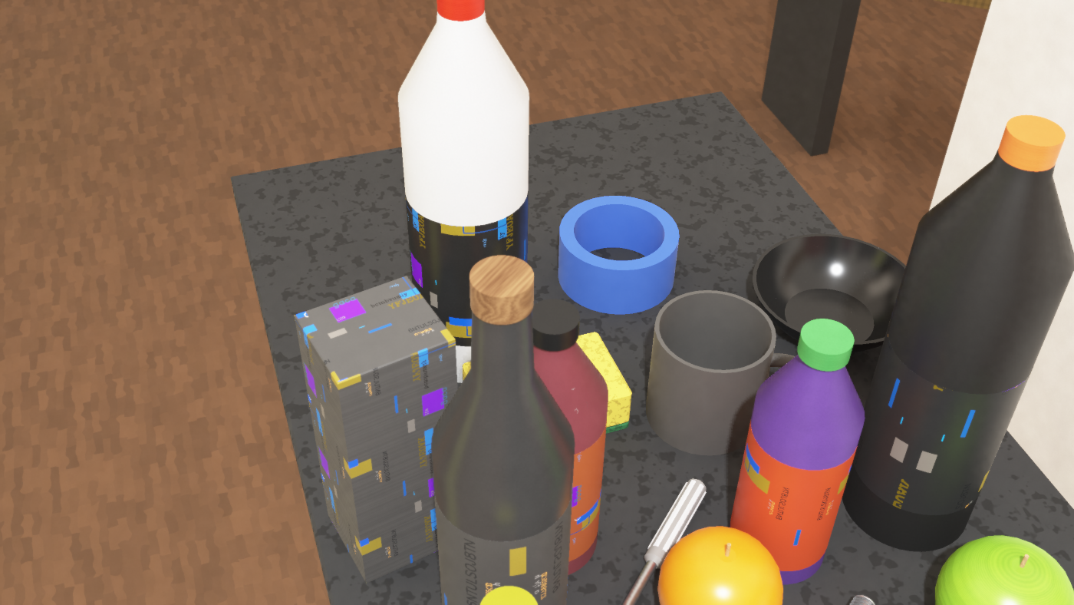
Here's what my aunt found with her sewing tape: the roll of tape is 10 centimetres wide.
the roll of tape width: 10 centimetres
